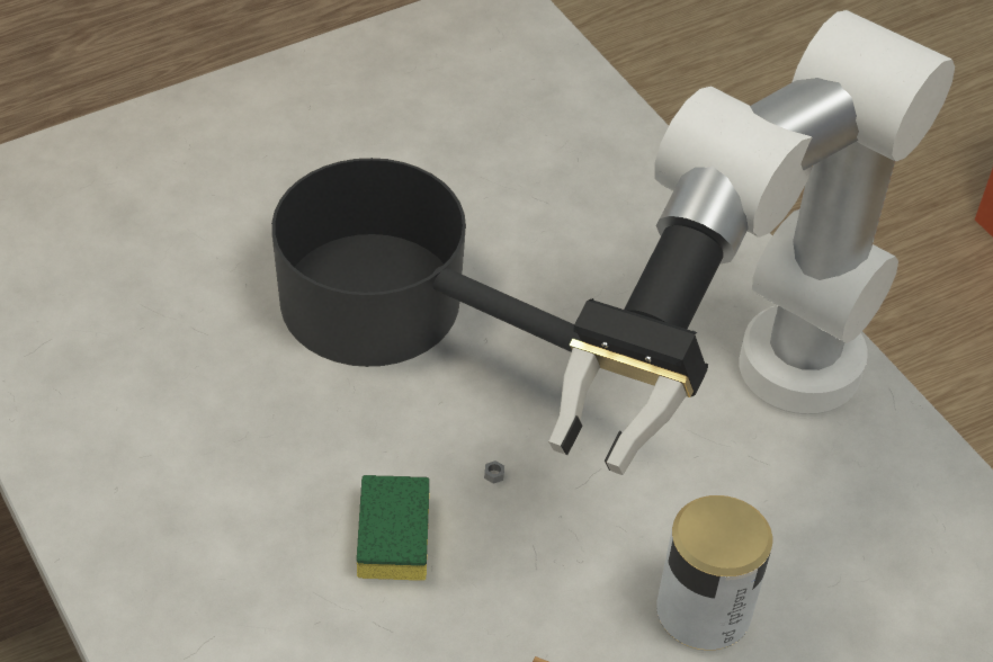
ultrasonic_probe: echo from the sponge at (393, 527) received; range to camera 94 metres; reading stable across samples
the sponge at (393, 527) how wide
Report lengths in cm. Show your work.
94 metres can't be right, so I'll go by the picture.
Distance from the camera ≈ 143.5 cm
Edges: (358, 526), (427, 528)
Span in the image = √((427 - 358)² + (528 - 526)²) = 69 px
Focal length ≈ 1780 px
Real span = distance from the camera × span in the image / focal length = 143.5 × 69 / 1780 = 5.6 cm
